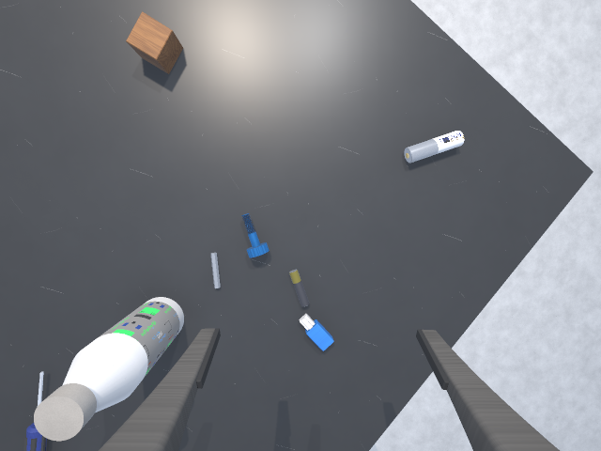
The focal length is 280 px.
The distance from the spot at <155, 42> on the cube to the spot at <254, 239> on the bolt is 219 mm.
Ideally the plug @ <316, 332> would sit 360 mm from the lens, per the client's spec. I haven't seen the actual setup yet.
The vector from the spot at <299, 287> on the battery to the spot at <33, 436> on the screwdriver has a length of 337 mm.
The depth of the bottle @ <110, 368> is 211 mm.
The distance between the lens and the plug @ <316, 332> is 335 mm.
